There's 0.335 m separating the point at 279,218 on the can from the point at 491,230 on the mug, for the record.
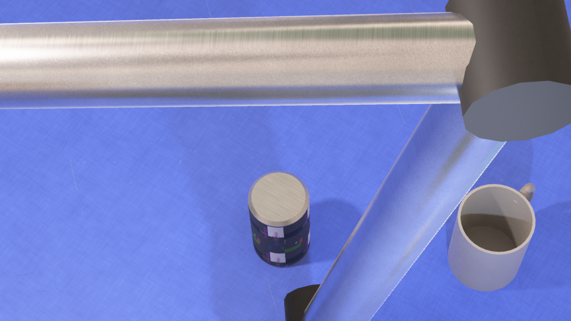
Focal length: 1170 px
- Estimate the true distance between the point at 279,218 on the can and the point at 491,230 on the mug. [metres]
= 0.335
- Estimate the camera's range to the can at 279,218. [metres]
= 1.533
